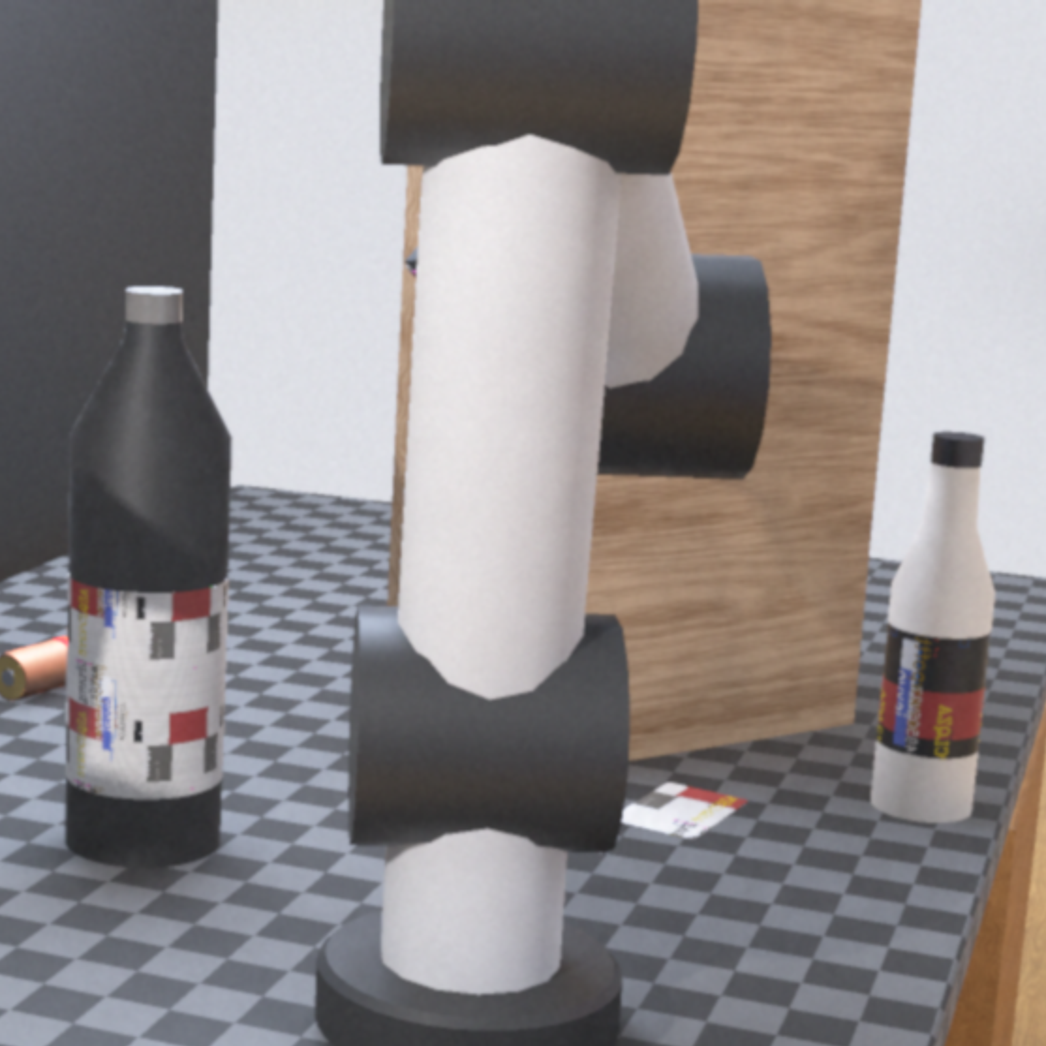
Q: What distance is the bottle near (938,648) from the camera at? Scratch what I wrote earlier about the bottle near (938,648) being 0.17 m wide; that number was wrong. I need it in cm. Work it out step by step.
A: Actual span ~ 5.8 cm
Edge pixels: (890, 621), (990, 632)
Span in the image = sqrt((990 - 890)**2 + (632 - 621)**2) = 101 px
Focal length ~ 2260 px
Depth = focal length * actual span / span in the image = 2260 * 5.8 / 101 = 129.8 cm
